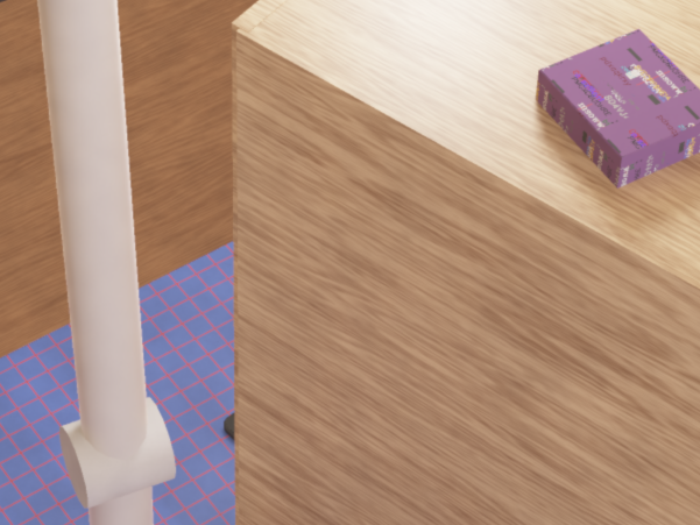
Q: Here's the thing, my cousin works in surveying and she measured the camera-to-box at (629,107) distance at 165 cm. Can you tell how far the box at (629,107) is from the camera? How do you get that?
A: Distance ≈ 165.0 cm (as stated)
So the depth is 165.0 cm.
